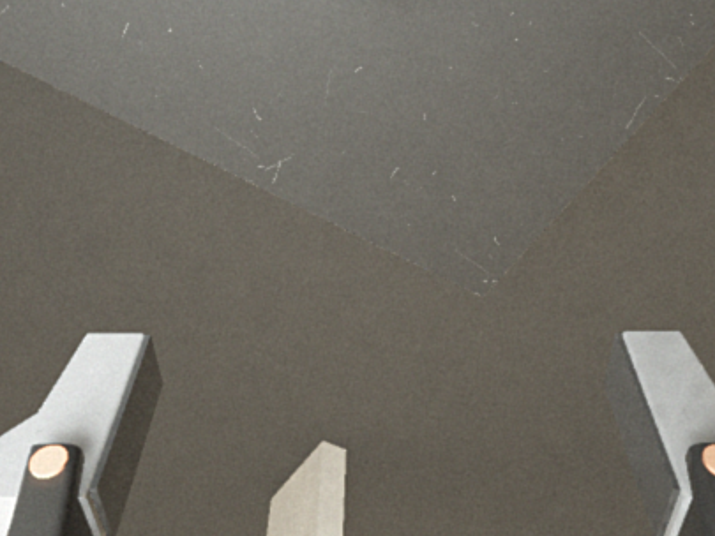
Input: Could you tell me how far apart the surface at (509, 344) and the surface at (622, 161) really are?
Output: about 452 millimeters
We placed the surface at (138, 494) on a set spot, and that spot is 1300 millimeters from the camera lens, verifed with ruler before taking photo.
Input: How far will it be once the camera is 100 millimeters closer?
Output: 1200 millimeters
